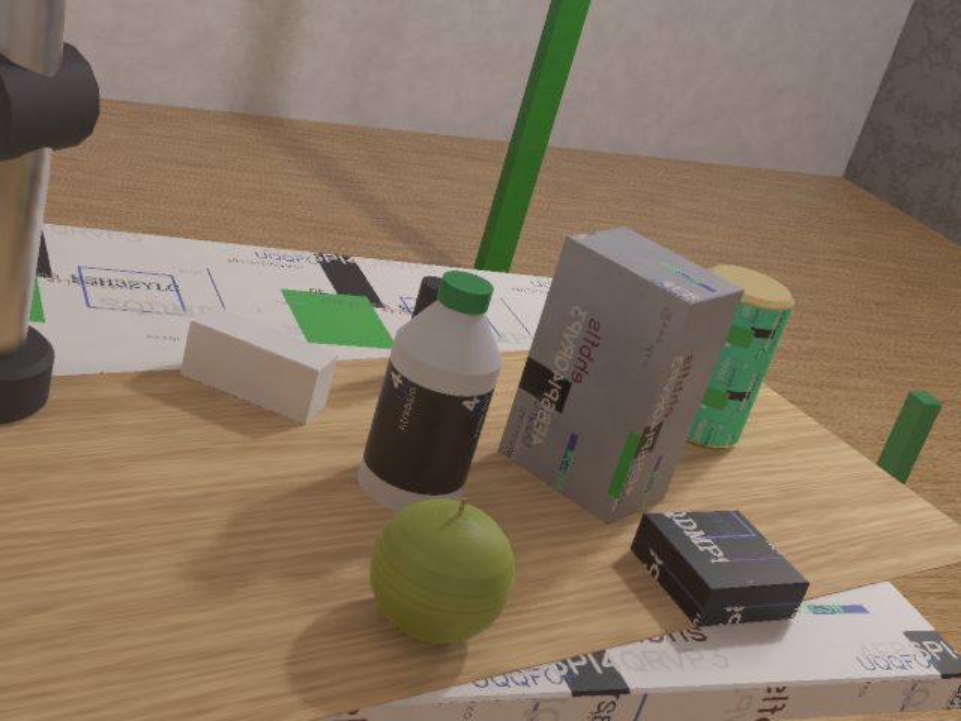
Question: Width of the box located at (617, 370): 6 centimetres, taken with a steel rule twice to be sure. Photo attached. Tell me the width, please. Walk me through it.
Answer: Actual span ≈ 6.0 cm (your figure)
Answer: 6.0 cm
